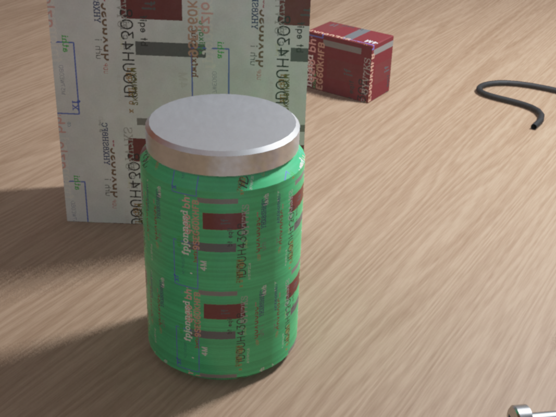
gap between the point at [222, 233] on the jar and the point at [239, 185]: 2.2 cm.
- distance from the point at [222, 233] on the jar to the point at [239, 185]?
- 2.2 cm
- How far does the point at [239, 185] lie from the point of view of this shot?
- ~36.4 cm
